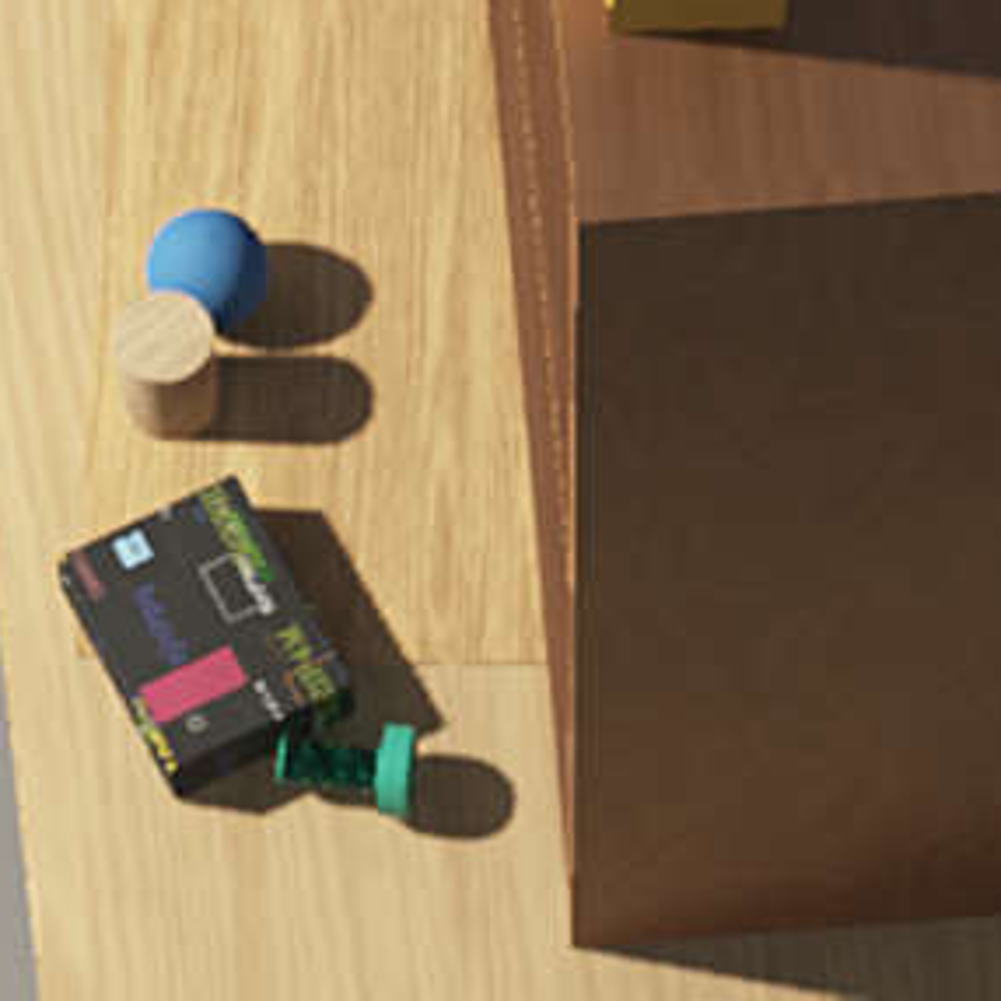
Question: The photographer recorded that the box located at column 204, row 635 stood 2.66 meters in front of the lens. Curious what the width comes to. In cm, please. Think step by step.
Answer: Distance: about 266.0 cm (given)
Opposite edges: (112, 685), (294, 587)
Span in pixels = sqrt((294 - 112)^2 + (685 - 587)^2) = 207 px
Focal length: about 6550 px
Real span = distance * span in pixels / focal length = 266.0 * 207 / 6550 = 8.4 cm
